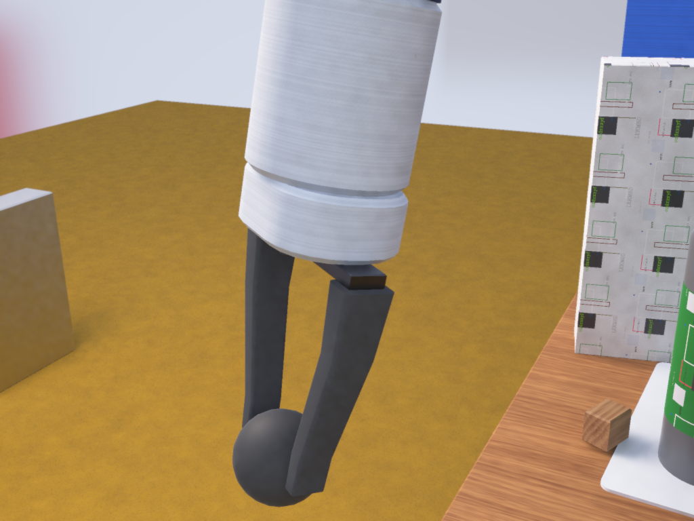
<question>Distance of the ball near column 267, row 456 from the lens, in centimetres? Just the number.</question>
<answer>34.2</answer>
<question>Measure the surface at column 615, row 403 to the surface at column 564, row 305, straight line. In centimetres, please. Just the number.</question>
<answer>205.1</answer>
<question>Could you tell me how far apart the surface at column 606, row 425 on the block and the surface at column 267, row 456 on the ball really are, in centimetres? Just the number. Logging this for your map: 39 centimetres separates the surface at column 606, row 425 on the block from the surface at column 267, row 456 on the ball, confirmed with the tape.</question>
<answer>39</answer>
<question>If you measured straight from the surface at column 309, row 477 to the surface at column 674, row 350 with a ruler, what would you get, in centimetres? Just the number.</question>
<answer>38.2</answer>
